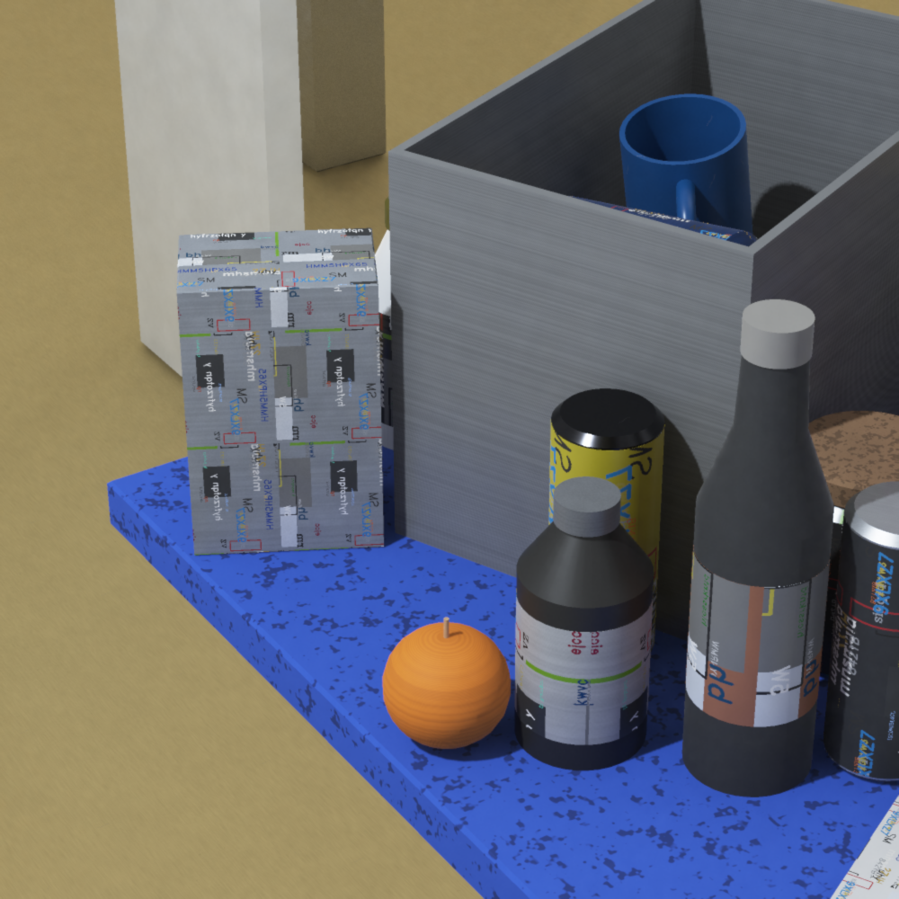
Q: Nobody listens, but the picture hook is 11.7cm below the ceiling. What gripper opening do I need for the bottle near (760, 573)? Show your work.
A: Depth ~ 108.5 cm
Edges: (694, 543), (830, 553)
Span in the image = sqrt((830 - 694)**2 + (553 - 543)**2) = 136 px
Focal length ~ 2500 px
Real span = depth * span in the image / focal length = 108.5 * 136 / 2500 = 5.9 cm
